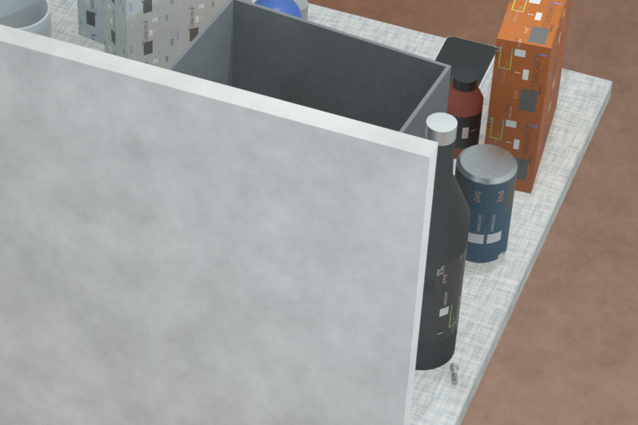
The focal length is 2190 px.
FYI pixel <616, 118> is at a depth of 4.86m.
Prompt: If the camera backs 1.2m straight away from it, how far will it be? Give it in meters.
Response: 6.06m.

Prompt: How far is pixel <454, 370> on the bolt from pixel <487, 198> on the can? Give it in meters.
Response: Around 0.25m.

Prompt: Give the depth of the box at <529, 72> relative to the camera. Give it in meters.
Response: Around 3.05m.

